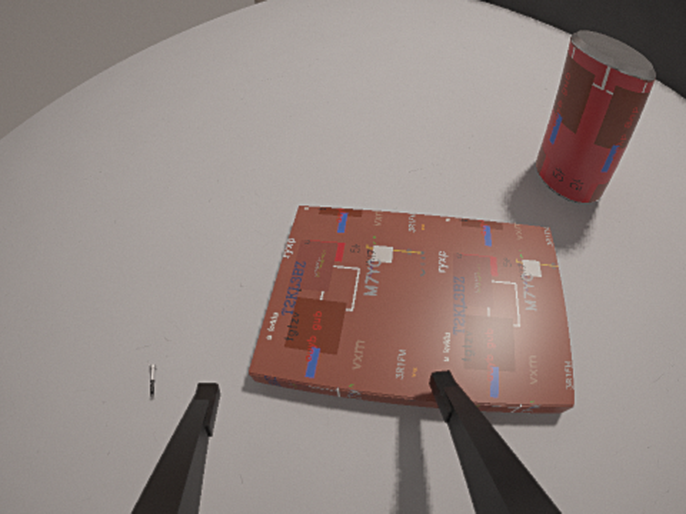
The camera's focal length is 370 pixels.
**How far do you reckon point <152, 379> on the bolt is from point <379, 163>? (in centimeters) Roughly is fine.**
~23 centimeters.

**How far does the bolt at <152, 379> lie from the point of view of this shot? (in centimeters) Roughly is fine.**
~19 centimeters.

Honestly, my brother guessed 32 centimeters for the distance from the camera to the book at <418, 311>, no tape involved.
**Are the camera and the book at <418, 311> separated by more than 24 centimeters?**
No.

